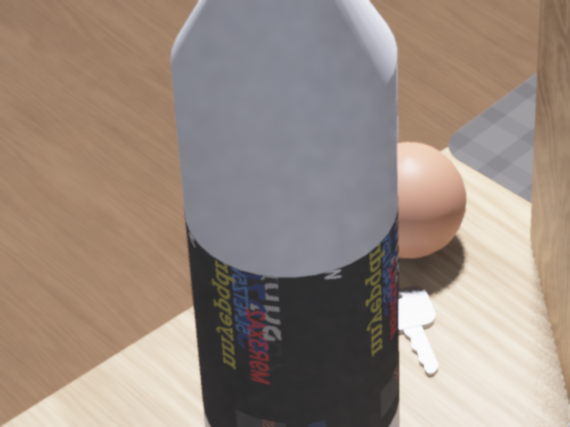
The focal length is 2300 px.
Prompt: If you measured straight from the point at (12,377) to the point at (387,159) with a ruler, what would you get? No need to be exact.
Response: Approximately 120 cm.

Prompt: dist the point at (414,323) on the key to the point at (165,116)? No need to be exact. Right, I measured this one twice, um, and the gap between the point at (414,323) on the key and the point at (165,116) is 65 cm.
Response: I get 65 cm.

